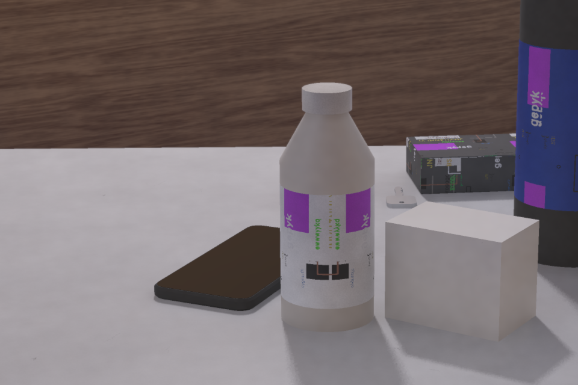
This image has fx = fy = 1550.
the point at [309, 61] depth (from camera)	363cm.
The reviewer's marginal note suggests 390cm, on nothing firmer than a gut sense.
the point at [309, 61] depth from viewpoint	363cm.
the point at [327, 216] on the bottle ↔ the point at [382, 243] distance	19cm.
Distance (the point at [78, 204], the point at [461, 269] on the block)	39cm.
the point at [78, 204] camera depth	121cm.
